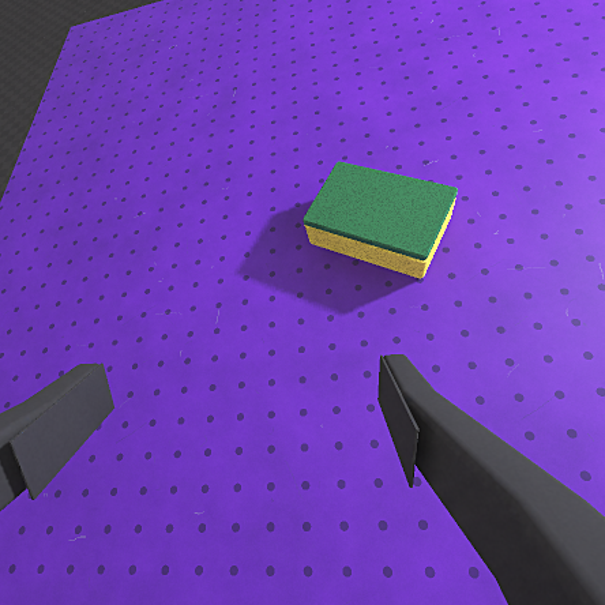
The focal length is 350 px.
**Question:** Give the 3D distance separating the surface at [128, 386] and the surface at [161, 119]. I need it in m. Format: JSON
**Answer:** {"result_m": 0.315}

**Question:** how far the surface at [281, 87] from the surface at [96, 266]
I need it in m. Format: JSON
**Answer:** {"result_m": 0.272}

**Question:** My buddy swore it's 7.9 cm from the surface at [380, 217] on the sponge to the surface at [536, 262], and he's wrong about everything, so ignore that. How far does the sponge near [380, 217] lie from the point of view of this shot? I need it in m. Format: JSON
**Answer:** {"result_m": 0.259}

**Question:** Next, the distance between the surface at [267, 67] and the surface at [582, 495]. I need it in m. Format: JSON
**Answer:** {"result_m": 0.486}

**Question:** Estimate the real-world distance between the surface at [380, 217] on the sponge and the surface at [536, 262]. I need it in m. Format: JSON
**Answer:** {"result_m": 0.115}

